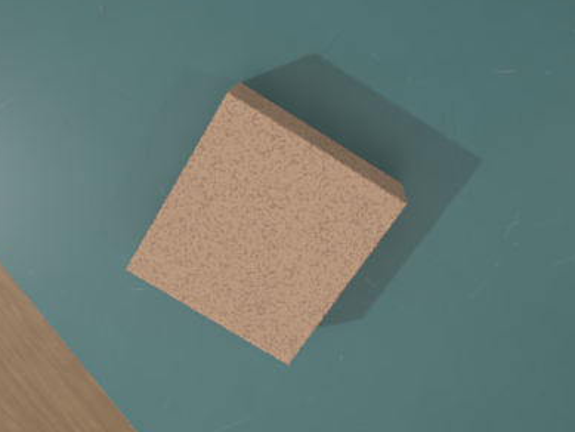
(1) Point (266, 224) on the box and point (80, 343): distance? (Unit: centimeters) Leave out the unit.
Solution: 17.4
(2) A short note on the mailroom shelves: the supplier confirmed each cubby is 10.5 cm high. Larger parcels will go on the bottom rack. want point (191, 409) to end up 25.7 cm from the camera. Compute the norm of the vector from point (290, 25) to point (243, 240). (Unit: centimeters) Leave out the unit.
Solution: 12
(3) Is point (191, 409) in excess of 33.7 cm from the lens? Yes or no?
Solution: yes
